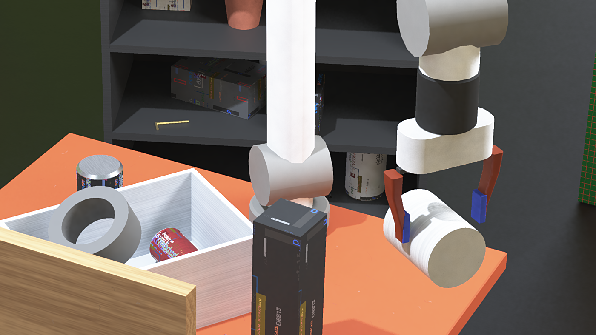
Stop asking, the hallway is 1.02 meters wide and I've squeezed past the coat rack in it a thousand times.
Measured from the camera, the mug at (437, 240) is 2.24 meters away.
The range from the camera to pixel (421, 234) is 2.26 meters.
